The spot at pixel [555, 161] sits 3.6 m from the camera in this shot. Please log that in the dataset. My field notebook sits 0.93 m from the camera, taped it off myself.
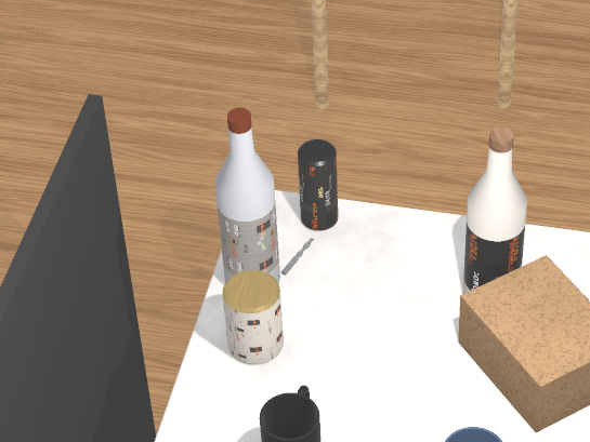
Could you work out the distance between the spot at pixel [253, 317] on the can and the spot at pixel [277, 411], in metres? 0.14 m
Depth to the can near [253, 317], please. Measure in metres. 2.27 m
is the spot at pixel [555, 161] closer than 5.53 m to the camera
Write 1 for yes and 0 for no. 1
